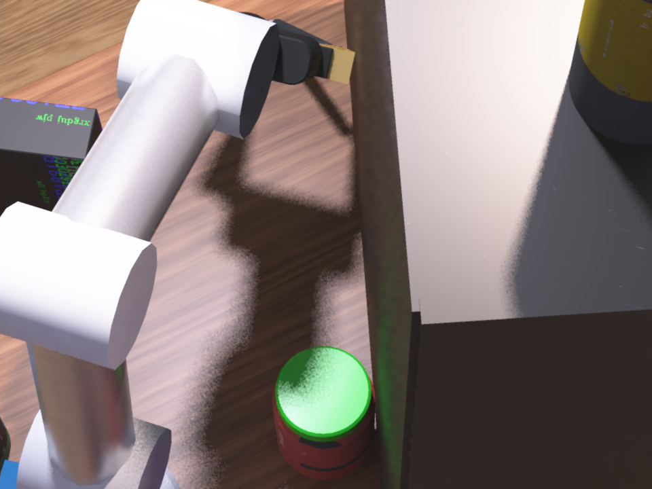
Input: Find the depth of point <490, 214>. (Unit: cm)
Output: Roughly 79.5 cm from the viewpoint.
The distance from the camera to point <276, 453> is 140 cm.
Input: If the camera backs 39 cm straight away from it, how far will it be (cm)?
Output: Going by the figure you gave, it's 179 cm.
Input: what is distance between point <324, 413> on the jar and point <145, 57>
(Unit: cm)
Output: Straight line: 31.3 cm.
